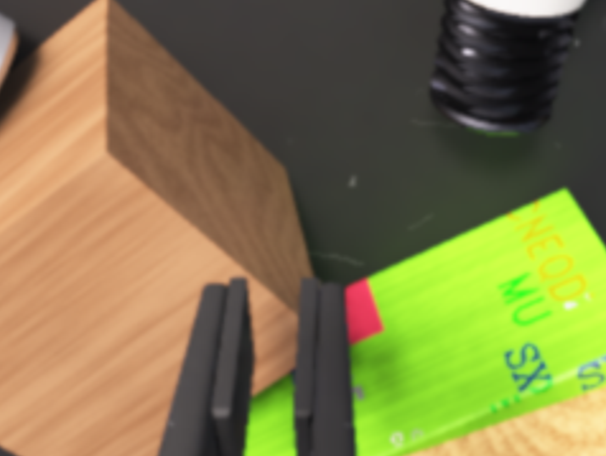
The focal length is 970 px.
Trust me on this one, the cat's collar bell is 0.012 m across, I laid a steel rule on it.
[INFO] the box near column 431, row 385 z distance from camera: 0.215 m
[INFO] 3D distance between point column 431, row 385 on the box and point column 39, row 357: 0.088 m
